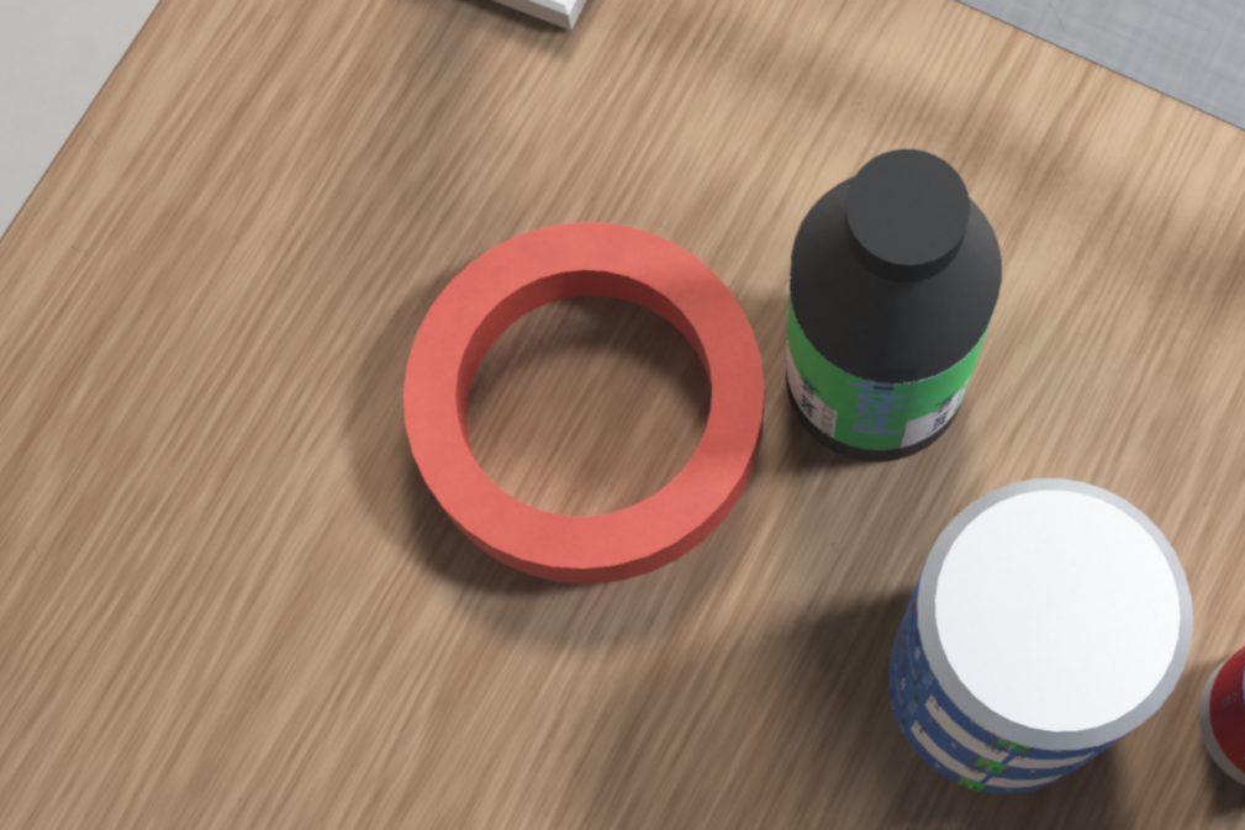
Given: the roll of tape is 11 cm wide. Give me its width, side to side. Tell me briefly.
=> Based on your figure, 11 cm.
